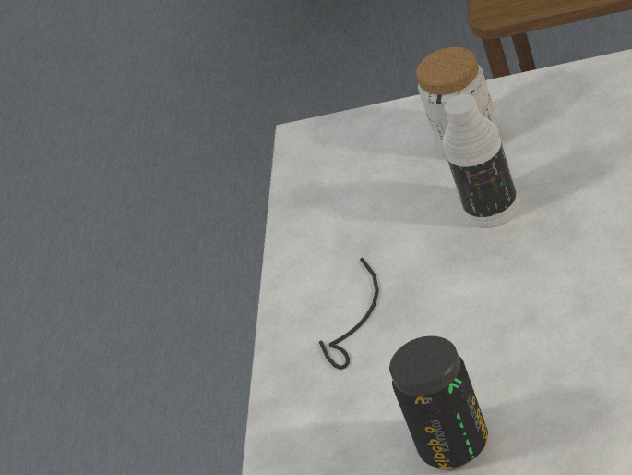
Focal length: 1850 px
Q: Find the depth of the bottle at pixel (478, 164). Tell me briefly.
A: Depth: 1.75 m.
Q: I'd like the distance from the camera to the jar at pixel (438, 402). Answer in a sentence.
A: The depth is 1.52 m.
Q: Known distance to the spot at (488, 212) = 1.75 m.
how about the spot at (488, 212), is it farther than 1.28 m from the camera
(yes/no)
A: Yes
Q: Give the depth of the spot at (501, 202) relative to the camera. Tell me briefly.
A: Depth: 1.75 m.
